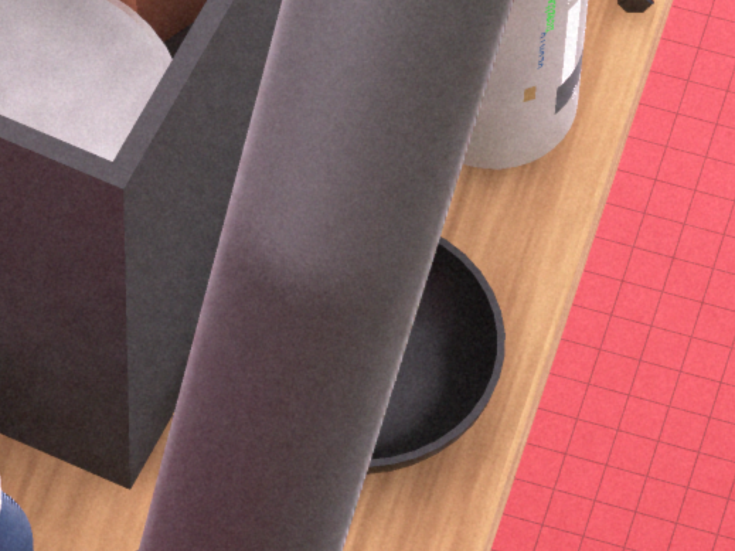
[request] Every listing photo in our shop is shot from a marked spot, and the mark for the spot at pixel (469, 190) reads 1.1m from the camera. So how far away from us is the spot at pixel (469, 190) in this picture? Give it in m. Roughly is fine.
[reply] 1.1m.
